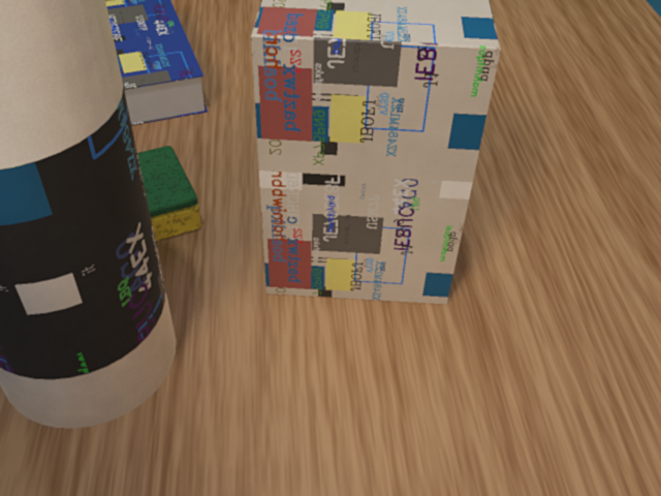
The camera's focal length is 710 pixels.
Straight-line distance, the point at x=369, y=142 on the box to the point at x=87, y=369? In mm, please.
161 millimeters.

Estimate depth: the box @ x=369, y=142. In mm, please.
325 millimeters.

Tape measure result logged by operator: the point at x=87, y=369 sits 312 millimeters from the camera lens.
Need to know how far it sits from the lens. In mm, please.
312 millimeters.

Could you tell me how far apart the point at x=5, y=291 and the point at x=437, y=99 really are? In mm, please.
192 millimeters.

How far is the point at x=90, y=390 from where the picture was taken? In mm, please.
322 millimeters.

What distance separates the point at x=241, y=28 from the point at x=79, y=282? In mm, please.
402 millimeters.

